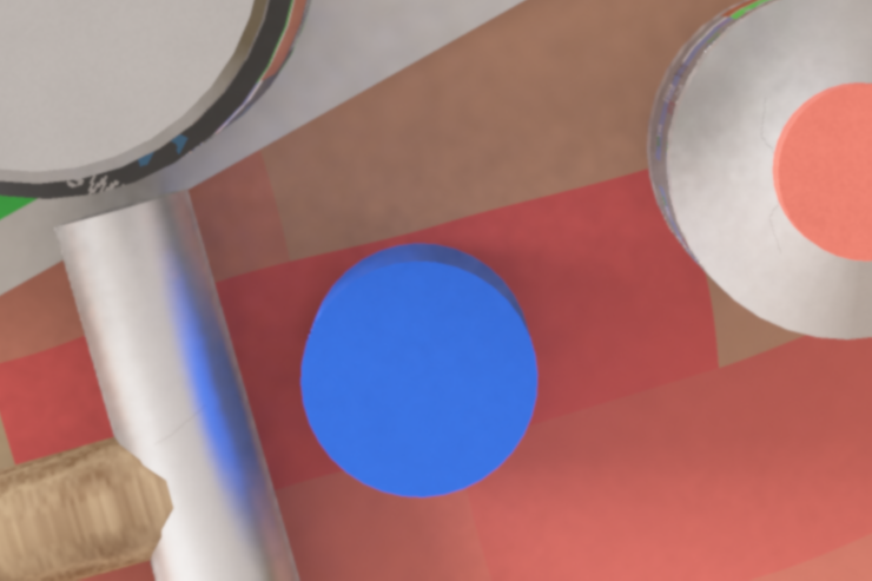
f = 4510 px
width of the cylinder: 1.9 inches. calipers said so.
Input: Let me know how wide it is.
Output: 1.9 inches wide.
